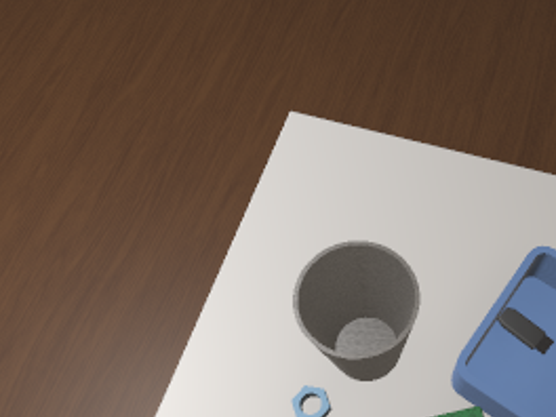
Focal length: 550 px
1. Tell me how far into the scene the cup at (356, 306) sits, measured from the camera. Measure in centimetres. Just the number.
42.2
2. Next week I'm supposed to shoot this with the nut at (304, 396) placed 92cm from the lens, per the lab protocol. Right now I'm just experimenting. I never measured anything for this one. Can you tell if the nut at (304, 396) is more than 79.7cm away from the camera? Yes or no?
No
